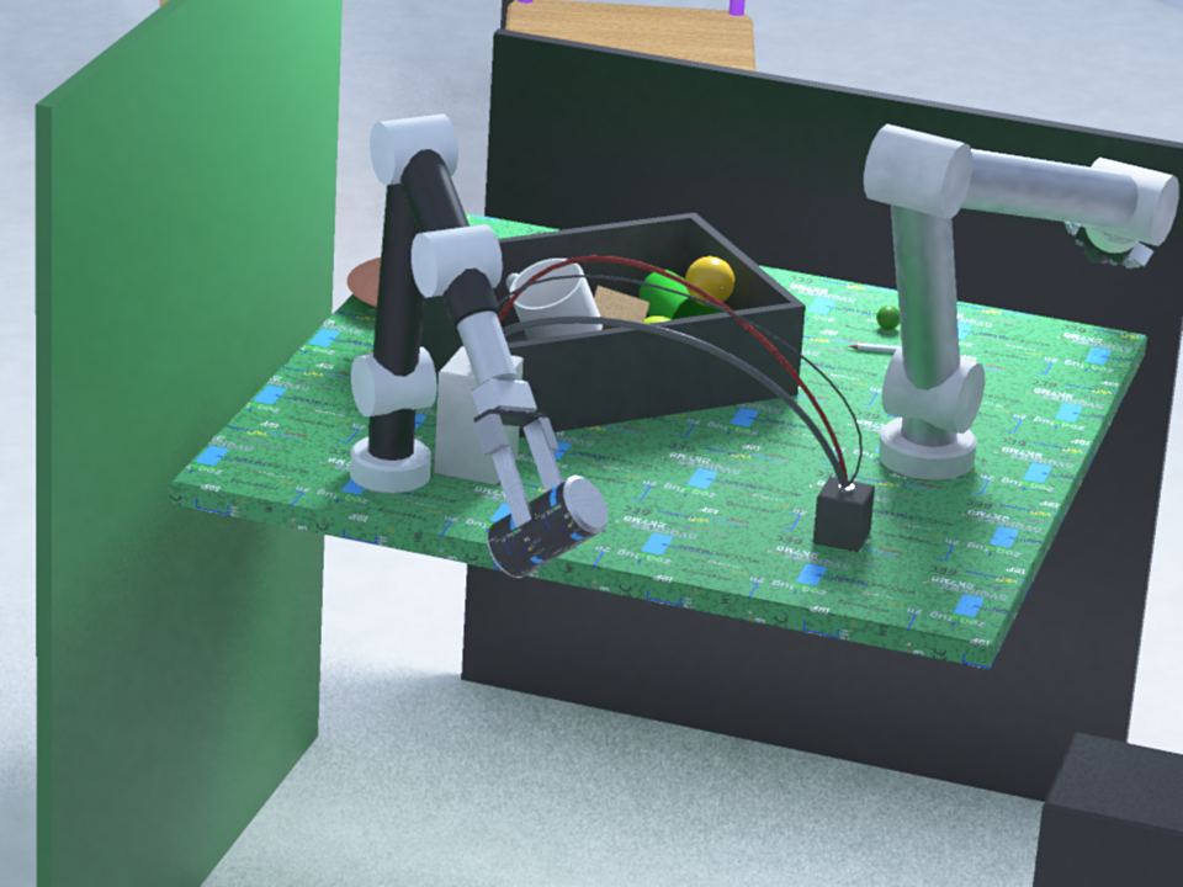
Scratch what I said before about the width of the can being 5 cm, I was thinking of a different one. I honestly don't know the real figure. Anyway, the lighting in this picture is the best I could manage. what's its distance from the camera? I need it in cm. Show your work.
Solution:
Physical size: about 6.5 cm
Endpoints: (531, 500), (562, 553)
Size in pixels = sqrt((562 - 531)^2 + (553 - 500)^2) = 61 px
Focal length: about 4090 px
Depth = focal length * physical size / size in pixels = 4090 * 6.5 / 61 = 435.8 cm
